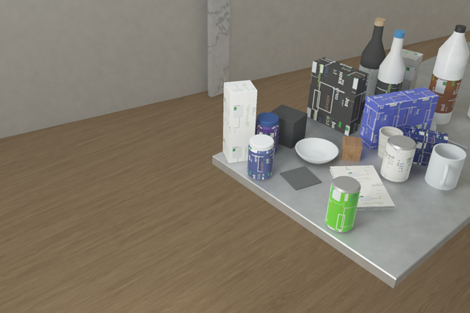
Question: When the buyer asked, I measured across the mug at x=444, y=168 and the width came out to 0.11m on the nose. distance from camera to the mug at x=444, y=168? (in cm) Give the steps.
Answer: Physical size ≈ 11.0 cm (from the question)
Edges: (429, 161), (460, 171)
Size in the image = √((460 − 429)² + (171 − 161)²) = 33 px
Focal length ≈ 500 px
Depth = focal length × physical size / size in the image = 500 × 11.0 / 33 = 166.7 cm
